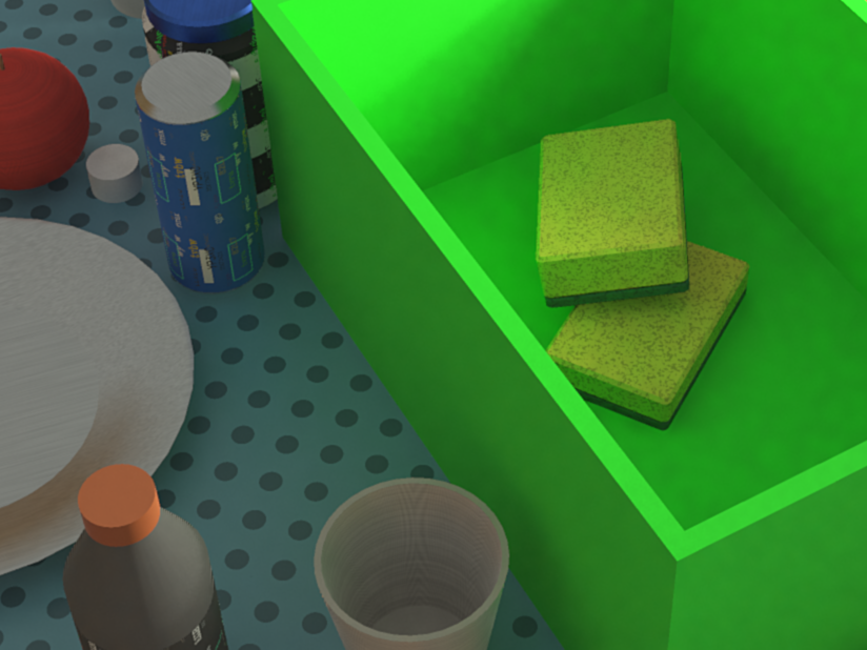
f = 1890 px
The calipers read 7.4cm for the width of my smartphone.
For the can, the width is 5.2cm.
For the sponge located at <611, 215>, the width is 7.6cm.
